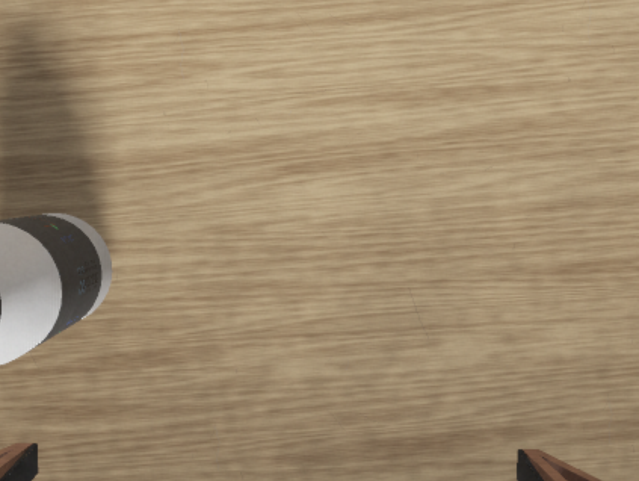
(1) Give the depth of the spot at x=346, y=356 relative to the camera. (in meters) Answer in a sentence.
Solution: Along the camera's viewing axis, the spot at x=346, y=356 is 0.314 m out.
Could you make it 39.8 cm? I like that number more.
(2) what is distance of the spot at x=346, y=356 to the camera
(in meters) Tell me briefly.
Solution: The spot at x=346, y=356 is at a depth of 0.314 m.
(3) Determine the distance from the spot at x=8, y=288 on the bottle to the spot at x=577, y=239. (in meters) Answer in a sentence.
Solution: Going straight from the spot at x=8, y=288 on the bottle to the spot at x=577, y=239 covers 0.215 m.
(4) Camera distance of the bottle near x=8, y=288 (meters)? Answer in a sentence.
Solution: In camera coordinates, the bottle near x=8, y=288 has a depth of 0.227 m.
